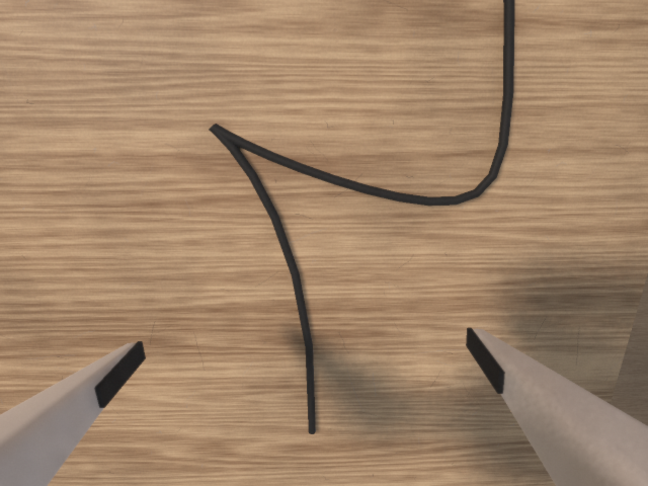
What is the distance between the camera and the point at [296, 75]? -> 0.14 meters
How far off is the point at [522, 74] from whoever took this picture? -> 0.142 meters
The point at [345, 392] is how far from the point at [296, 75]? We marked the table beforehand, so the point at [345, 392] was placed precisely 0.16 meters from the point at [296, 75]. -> 0.16 meters
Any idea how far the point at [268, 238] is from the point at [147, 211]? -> 0.056 meters
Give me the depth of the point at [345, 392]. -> 0.202 meters
